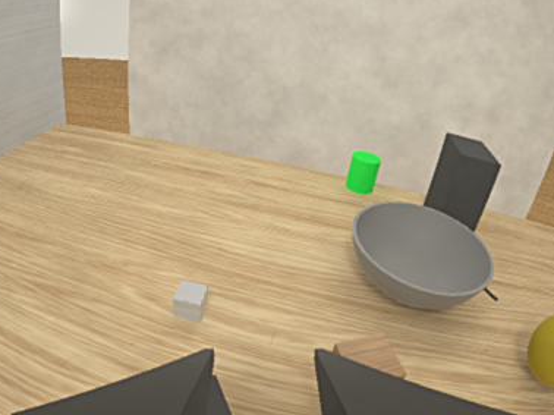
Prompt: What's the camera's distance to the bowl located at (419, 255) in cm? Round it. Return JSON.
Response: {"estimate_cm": 34}

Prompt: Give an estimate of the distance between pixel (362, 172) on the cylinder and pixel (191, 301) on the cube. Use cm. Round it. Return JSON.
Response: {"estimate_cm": 27}

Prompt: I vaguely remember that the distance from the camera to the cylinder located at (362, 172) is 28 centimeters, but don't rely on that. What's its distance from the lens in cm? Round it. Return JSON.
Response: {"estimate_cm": 43}

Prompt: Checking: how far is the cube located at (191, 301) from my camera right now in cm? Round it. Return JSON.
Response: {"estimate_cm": 24}

